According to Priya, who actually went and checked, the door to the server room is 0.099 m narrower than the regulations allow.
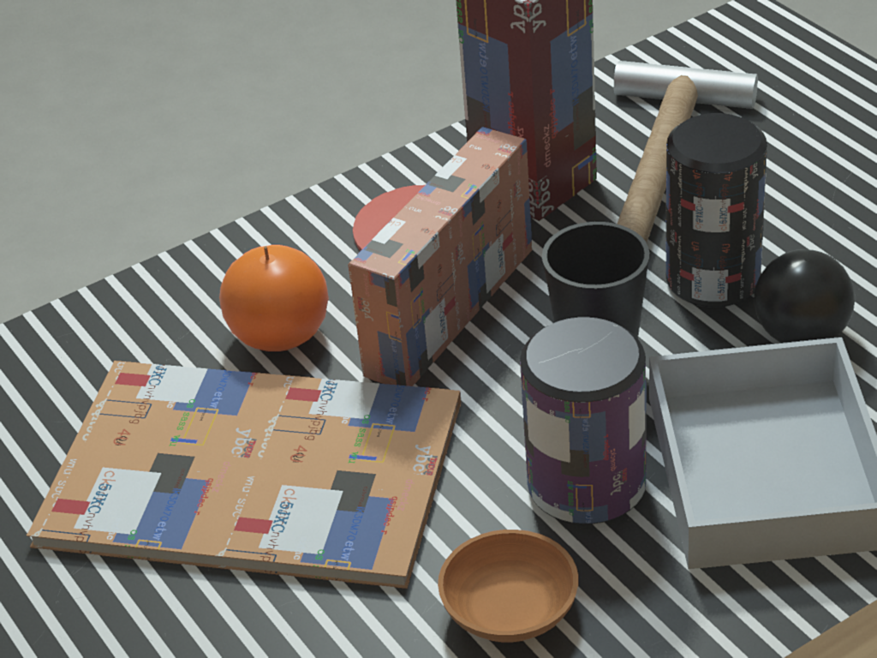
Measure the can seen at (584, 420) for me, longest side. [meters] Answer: 0.126 m
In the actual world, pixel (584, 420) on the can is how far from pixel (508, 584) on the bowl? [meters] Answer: 0.11 m
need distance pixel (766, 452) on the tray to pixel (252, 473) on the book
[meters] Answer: 0.325 m
